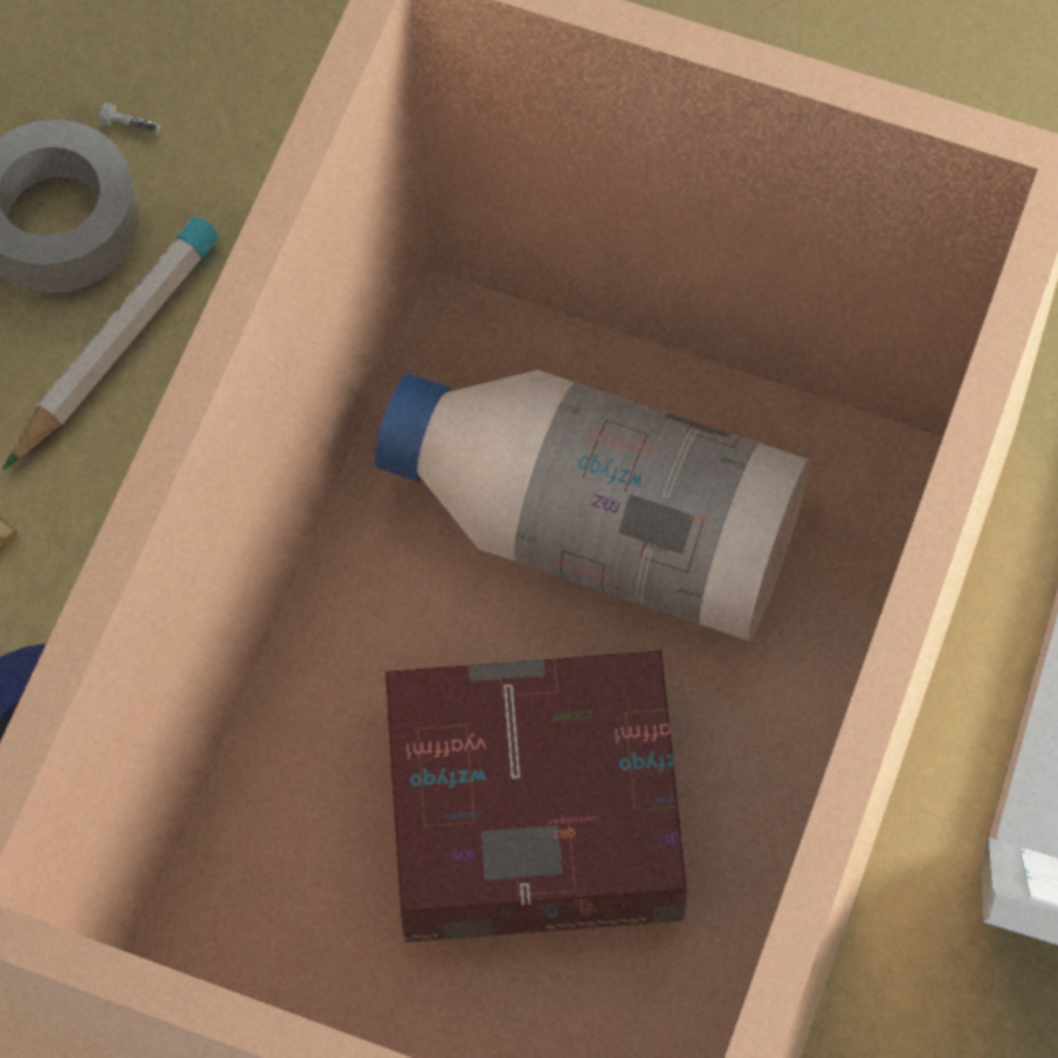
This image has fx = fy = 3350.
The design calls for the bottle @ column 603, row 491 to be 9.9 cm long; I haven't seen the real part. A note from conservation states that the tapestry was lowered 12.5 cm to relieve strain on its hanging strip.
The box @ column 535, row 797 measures 8 cm across.
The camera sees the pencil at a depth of 103.5 cm.
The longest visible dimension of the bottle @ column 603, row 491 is 12.5 cm.
